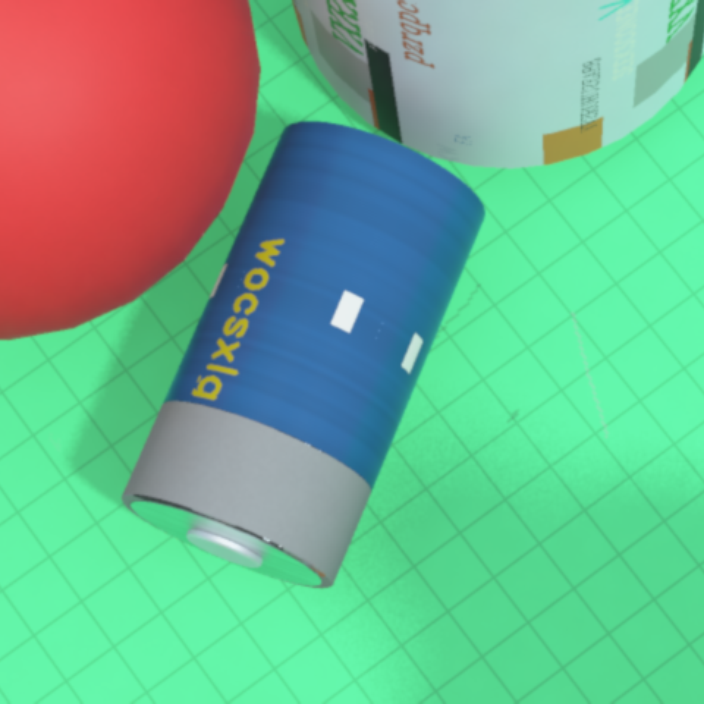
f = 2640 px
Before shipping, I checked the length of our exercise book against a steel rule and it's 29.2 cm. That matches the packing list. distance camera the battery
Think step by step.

True size ≈ 6.5 cm
Opposite edges: (219, 558), (397, 144)
Size in the image = √((397 - 219)² + (558 - 144)²) = 451 px
Depth = focal length × true size / size in the image = 2640 × 6.5 / 451 = 38.0 cm
